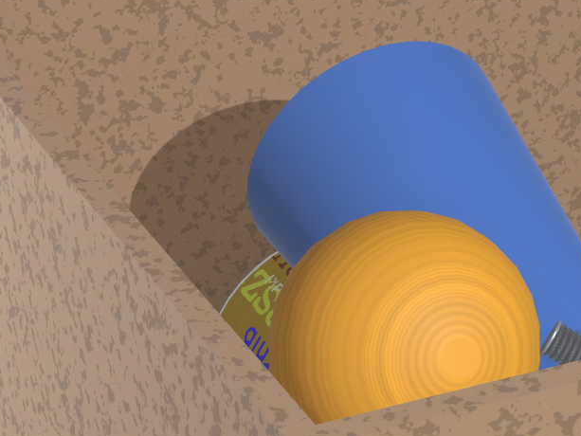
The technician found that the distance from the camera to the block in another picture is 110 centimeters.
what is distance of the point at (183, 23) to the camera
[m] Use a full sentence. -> The depth of the point at (183, 23) is 0.696 m.
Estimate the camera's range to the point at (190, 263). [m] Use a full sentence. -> The z-distance from the camera to the point at (190, 263) is 0.737 m.
